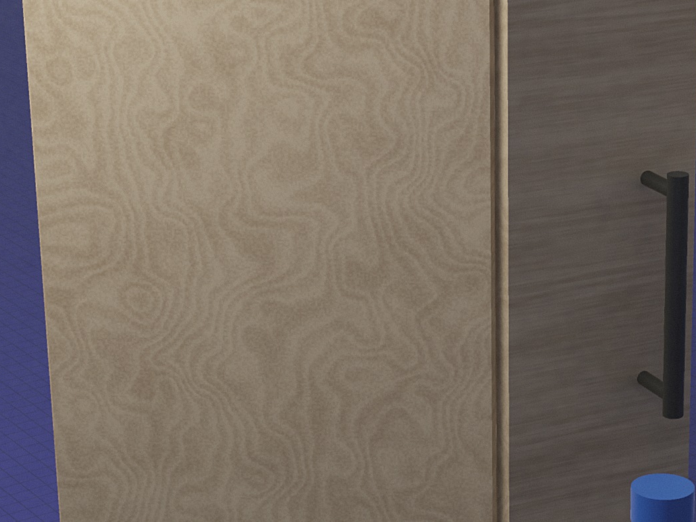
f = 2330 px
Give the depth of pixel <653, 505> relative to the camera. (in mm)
1087
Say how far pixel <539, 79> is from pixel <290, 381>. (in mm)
208
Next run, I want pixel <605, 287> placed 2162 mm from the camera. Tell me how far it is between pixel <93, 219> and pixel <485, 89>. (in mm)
217
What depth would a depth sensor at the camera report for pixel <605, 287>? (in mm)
1197
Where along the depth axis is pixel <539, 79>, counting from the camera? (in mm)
1145
